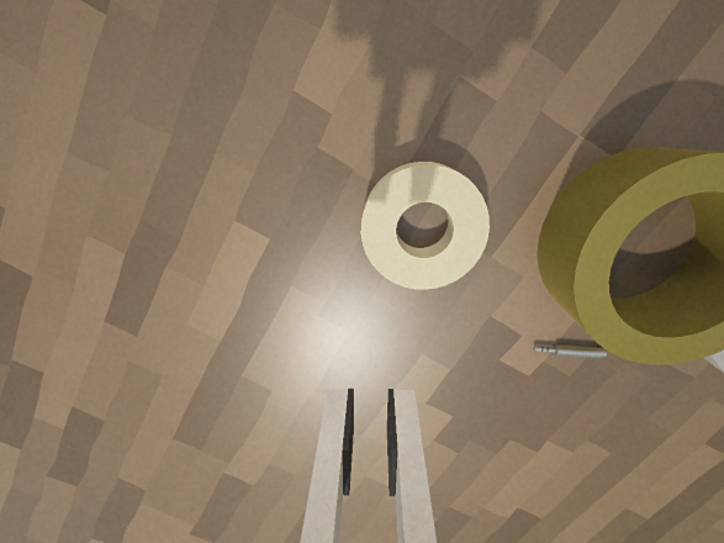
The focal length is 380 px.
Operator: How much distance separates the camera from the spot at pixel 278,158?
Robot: Around 0.219 m
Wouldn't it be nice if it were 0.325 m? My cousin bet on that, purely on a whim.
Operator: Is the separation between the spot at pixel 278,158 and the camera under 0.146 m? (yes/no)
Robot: No
